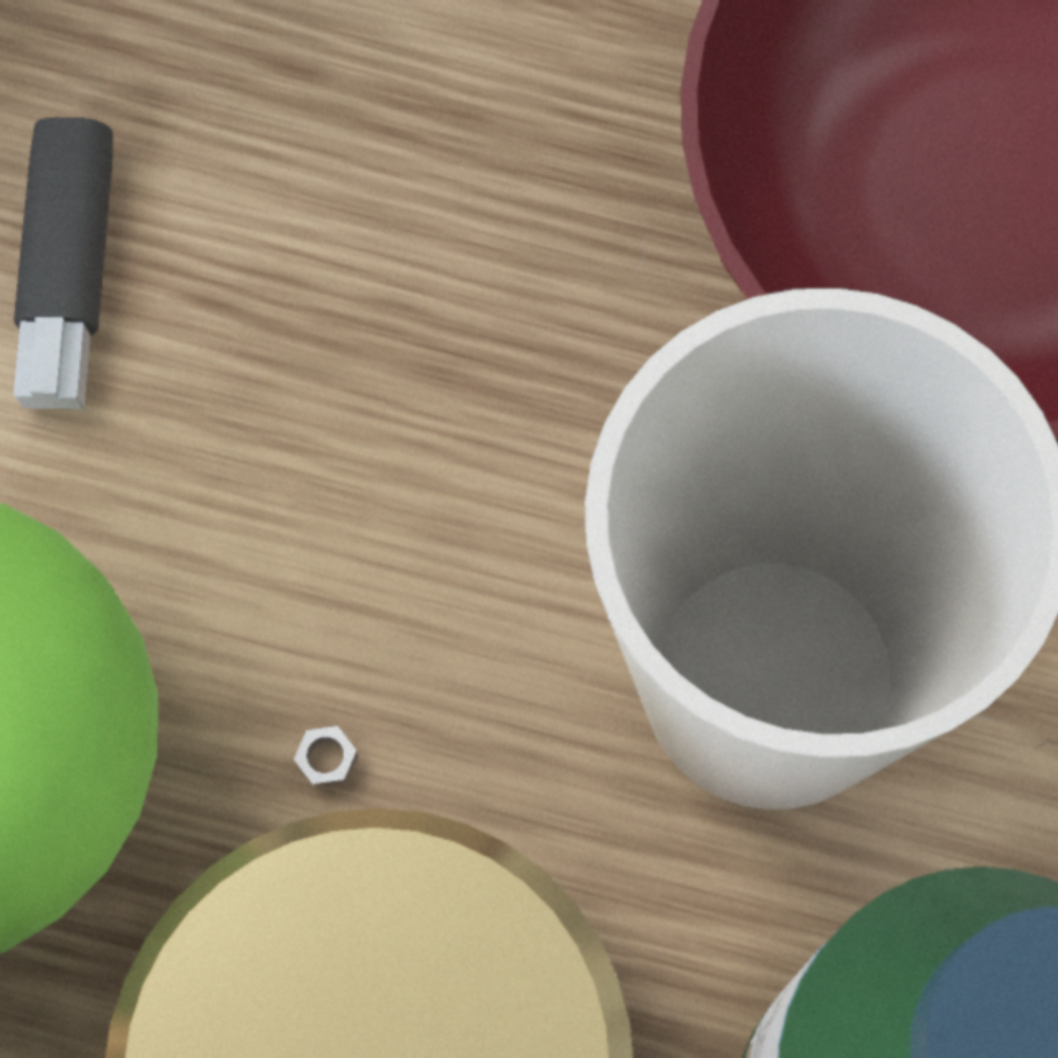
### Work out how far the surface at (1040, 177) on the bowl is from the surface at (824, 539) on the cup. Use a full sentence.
A string stretched from the surface at (1040, 177) on the bowl to the surface at (824, 539) on the cup would measure 92 millimeters.

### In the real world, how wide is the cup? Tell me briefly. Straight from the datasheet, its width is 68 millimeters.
The cup has a width of 68 millimeters.

